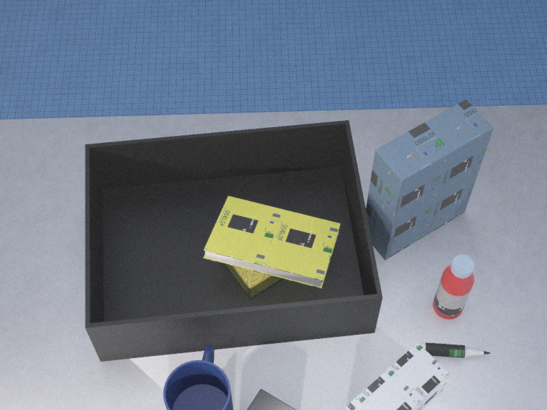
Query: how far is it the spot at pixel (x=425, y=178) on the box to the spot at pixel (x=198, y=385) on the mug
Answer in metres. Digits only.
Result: 0.43
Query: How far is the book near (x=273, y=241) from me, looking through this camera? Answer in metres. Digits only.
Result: 1.32
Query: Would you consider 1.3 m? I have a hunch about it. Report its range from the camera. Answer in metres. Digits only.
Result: 1.32
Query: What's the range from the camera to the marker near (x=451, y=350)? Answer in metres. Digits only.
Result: 1.29
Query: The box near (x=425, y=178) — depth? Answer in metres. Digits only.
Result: 1.23
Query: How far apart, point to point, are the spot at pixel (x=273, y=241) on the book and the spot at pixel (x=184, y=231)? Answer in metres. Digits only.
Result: 0.17
